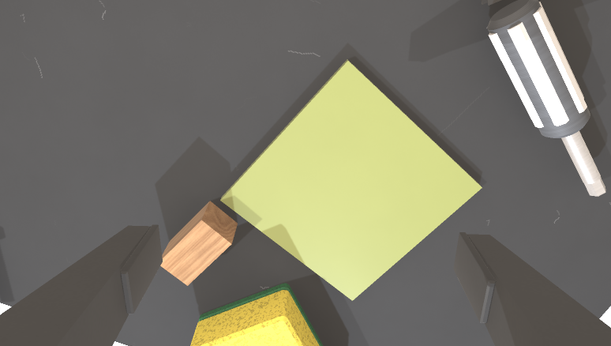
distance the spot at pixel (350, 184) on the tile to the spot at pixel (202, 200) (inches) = 3.5
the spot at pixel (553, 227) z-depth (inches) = 11.1
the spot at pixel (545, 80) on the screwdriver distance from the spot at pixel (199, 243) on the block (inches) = 7.8
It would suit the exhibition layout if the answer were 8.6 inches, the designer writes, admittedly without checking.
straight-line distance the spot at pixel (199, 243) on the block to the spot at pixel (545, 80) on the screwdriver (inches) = 7.8
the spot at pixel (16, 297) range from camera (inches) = 12
